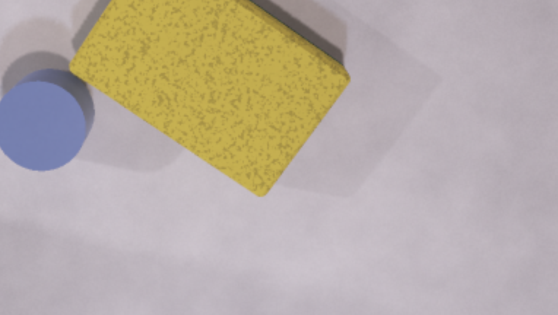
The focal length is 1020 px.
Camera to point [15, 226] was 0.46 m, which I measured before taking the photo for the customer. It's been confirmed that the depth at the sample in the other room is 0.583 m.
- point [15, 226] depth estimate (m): 0.46
